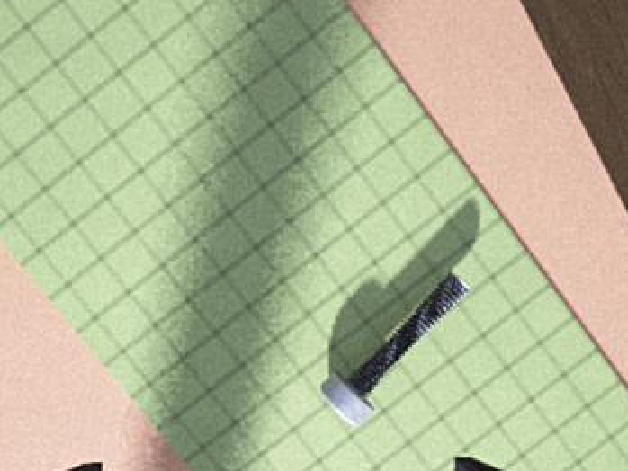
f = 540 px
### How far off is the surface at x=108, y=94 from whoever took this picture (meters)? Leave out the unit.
0.304

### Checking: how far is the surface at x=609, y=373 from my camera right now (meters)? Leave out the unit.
0.305

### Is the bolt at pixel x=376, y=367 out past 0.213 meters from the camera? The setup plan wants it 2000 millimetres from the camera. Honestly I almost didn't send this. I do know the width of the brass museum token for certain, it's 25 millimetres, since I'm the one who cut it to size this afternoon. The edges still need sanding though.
yes

